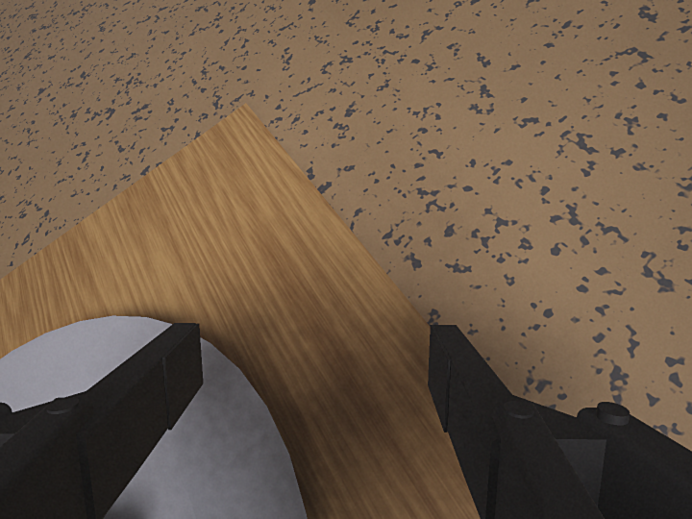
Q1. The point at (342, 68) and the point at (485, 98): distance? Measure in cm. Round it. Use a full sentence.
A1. In the real scene, the point at (342, 68) and the point at (485, 98) are separated by 8 cm, point to point.

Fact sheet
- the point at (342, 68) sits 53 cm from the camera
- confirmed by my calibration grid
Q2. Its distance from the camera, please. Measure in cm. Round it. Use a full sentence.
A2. Relative to the camera, the point at (342, 68) sits at a depth of 53 cm.

